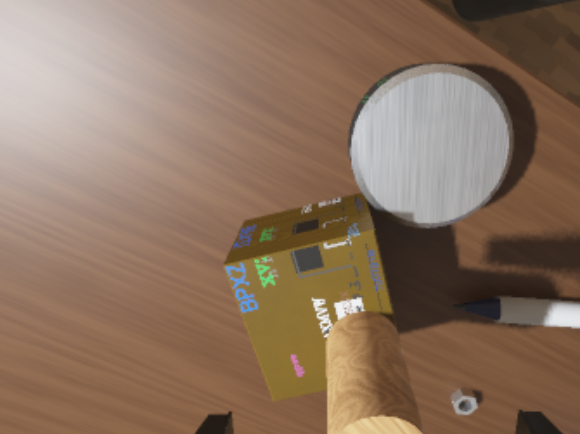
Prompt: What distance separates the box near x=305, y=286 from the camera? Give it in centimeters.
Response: Seen from the camera, the box near x=305, y=286 lies at a depth of 22.6 centimeters.

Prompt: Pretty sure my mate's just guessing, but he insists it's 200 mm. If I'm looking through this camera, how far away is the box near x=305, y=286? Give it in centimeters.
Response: Along the camera's viewing axis, the box near x=305, y=286 is 22.6 centimeters out.

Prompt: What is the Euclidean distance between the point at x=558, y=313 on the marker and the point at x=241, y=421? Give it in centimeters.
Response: The segment joining the point at x=558, y=313 on the marker and the point at x=241, y=421 has a length of 23.2 centimeters.

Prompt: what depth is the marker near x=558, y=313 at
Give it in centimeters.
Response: The depth at the marker near x=558, y=313 is 27.6 centimeters.

